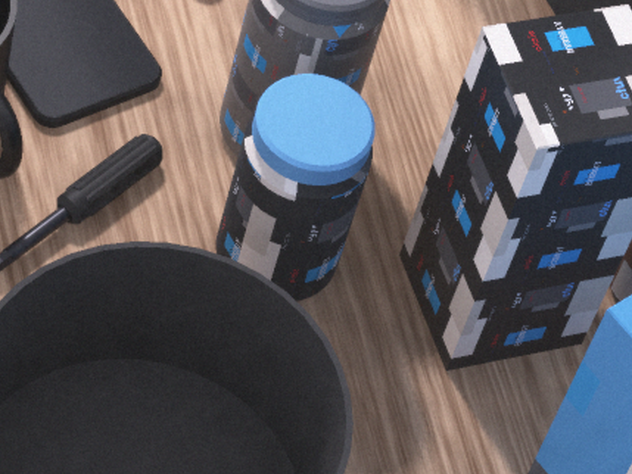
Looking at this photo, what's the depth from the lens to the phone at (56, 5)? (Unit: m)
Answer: 1.44
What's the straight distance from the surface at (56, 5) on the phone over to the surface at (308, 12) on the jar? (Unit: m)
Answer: 0.19
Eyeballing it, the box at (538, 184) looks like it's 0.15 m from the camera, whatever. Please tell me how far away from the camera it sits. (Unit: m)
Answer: 1.25
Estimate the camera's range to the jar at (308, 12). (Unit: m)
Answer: 1.31
